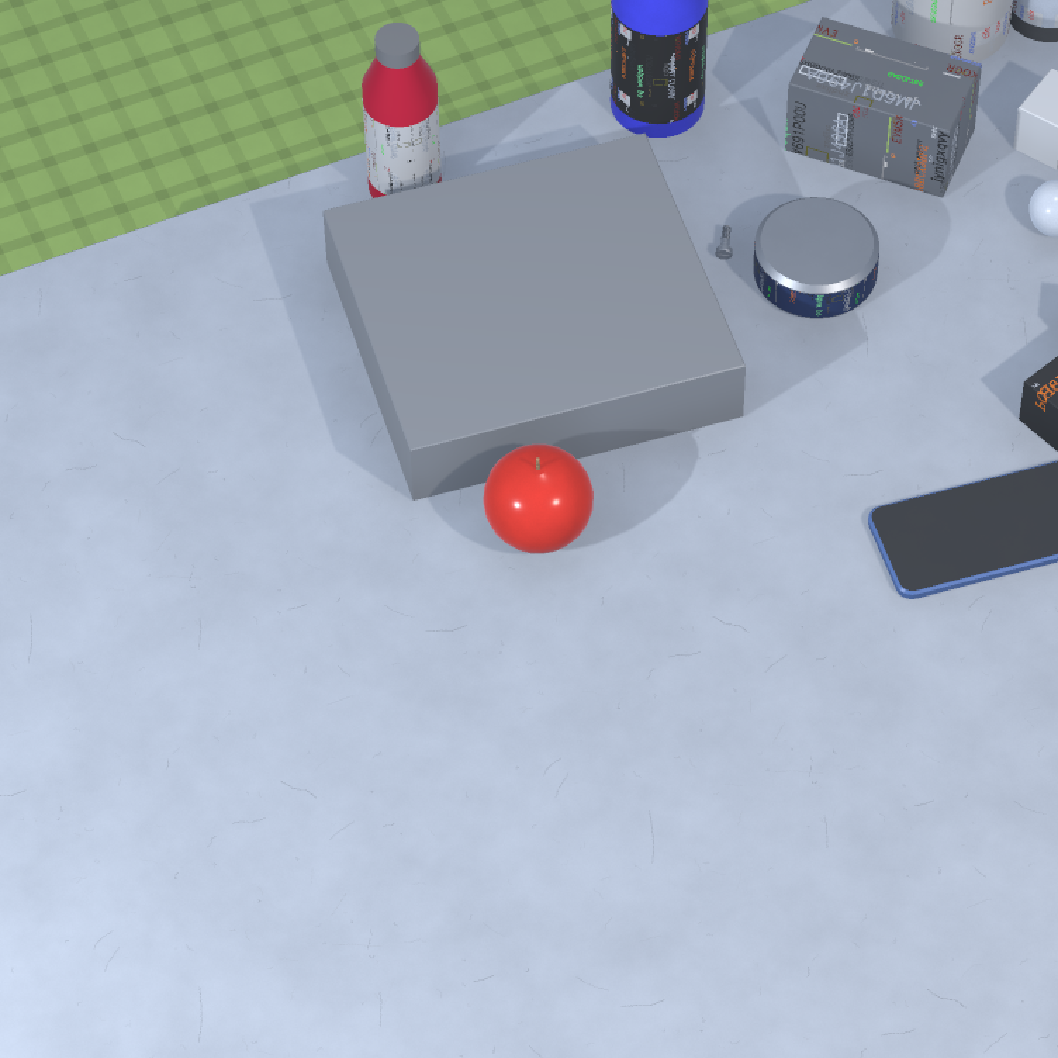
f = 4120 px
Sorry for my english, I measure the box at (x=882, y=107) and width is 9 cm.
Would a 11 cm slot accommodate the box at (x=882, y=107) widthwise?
yes
